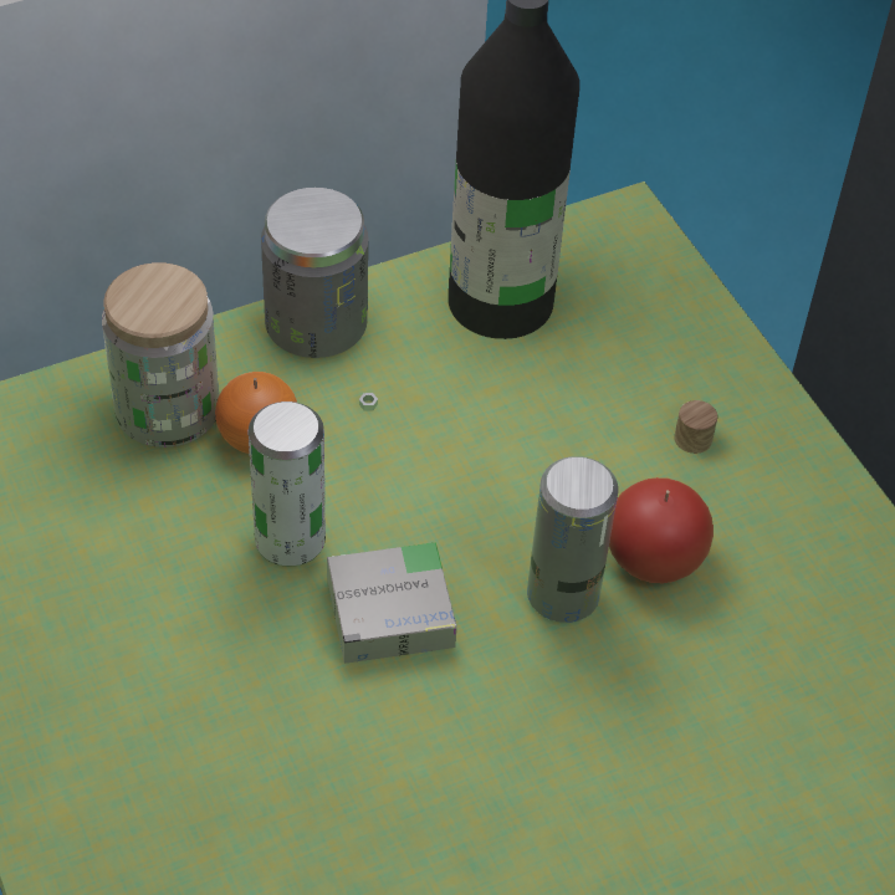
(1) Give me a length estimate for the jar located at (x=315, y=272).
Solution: about 0.14m
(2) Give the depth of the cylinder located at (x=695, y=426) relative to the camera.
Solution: about 1.48m
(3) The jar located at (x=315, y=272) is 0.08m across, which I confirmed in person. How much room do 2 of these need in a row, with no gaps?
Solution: 0.16m
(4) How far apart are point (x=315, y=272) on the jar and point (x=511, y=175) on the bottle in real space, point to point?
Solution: about 0.17m
